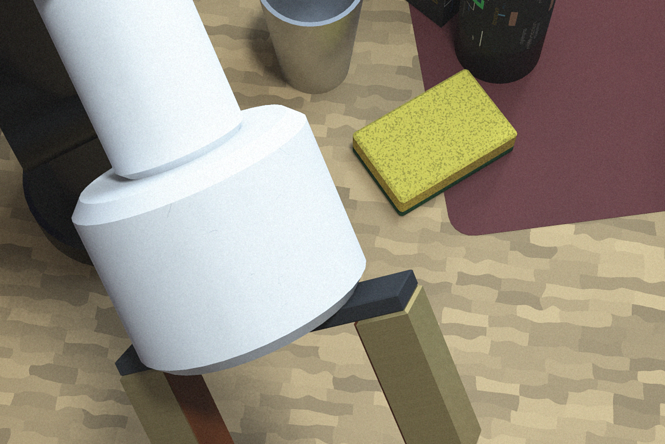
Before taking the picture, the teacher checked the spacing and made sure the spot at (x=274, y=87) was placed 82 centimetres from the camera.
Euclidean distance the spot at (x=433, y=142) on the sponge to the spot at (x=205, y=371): 42 centimetres.
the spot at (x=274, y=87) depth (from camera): 82 centimetres.
